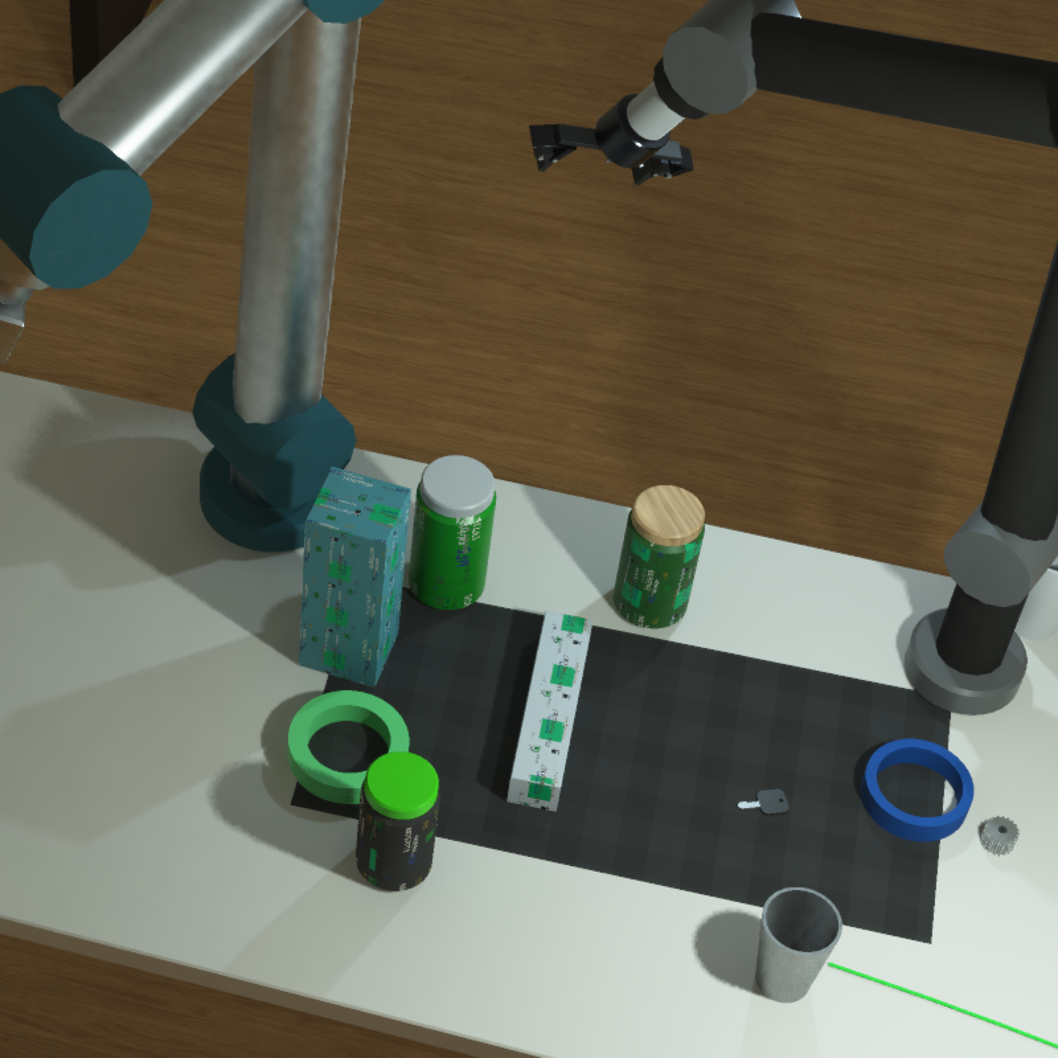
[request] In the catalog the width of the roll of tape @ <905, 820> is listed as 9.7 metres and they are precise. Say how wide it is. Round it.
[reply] 9.7 metres can't be right. It looks like about 0.1 metres.
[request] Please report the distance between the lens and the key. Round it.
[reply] 2.2 metres
